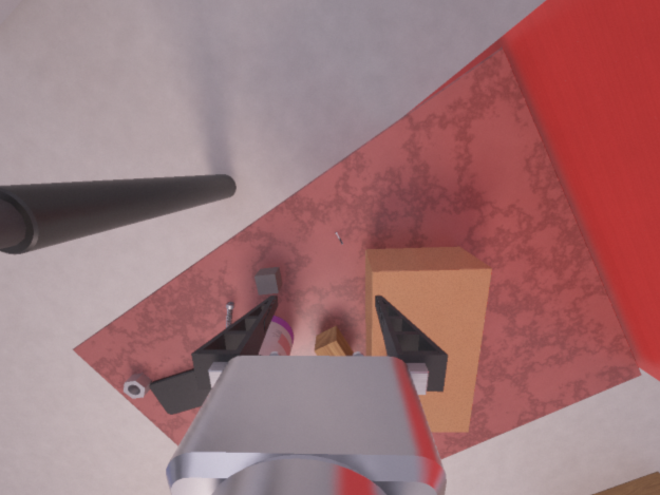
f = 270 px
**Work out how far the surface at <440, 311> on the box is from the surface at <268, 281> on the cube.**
approx. 212 mm

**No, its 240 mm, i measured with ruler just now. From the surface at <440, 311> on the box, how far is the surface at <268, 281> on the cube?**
240 mm

